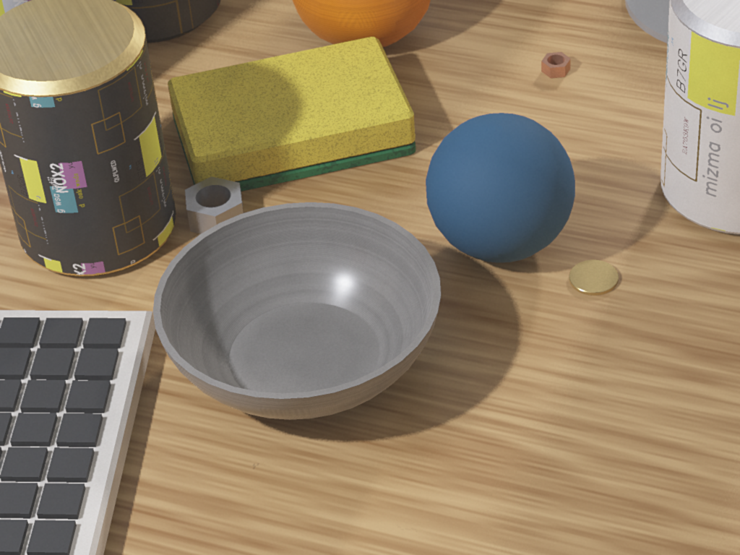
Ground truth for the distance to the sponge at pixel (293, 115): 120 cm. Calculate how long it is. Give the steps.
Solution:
Depth = 120.0 cm (from the question)
Opposite edges: (180, 140), (404, 94)
Size in pixels = √((404 − 180)² + (140 − 94)²) = 229 px
Focal length ≈ 1880 px
Physical size = depth × size in pixels ÷ focal length = 120.0 × 229 ÷ 1880 = 14.6 cm
